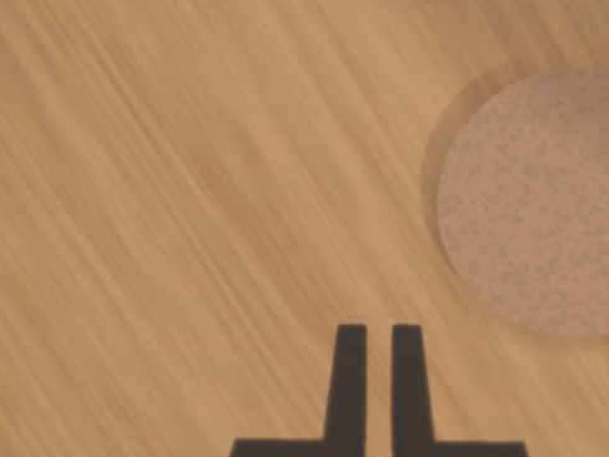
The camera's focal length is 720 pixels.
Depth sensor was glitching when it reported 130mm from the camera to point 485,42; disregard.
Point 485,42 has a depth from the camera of 248mm.
